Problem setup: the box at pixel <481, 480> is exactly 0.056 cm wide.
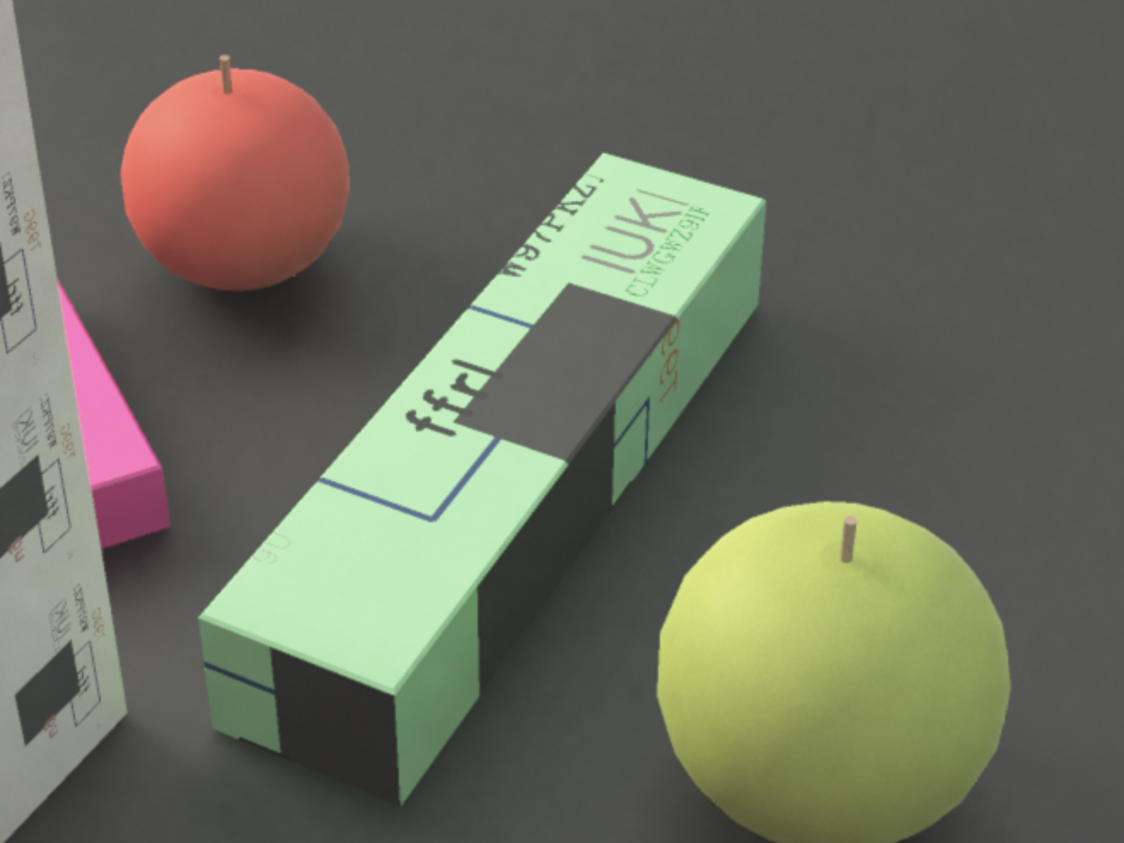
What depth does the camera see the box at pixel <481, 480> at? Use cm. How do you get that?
0.056 cm can't be right, so I'll go by the picture.
Real size ≈ 5.6 cm
Edge pixels: (393, 395), (590, 536)
Size in the image = √((590 − 393)² + (536 − 395)²) = 242 px
Focal length ≈ 2290 px
Depth = focal length × real size / size in the image = 2290 × 5.6 / 242 = 53.0 cm
